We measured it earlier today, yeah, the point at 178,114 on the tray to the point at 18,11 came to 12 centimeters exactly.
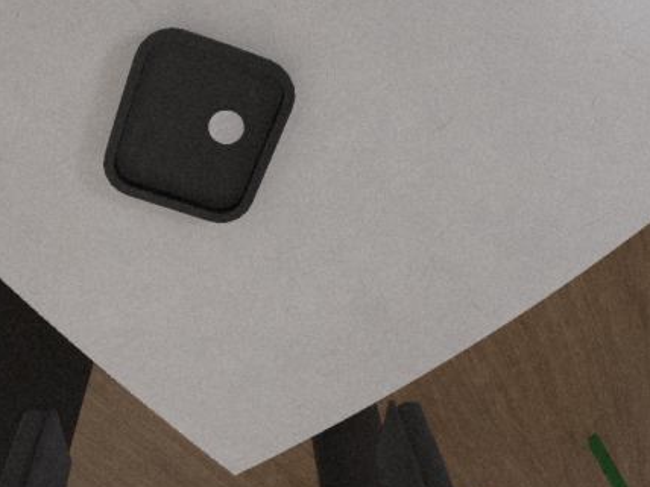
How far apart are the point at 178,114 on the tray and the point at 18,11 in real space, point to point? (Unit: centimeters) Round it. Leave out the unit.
12
